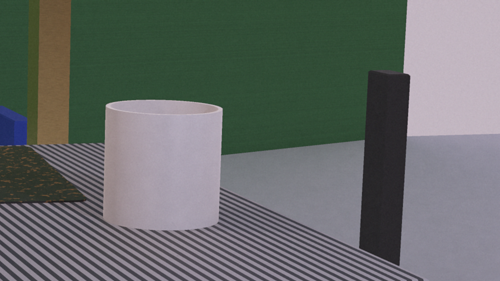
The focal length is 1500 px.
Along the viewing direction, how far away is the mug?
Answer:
1043 mm.
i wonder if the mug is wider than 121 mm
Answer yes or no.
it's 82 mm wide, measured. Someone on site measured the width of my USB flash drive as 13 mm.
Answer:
No.
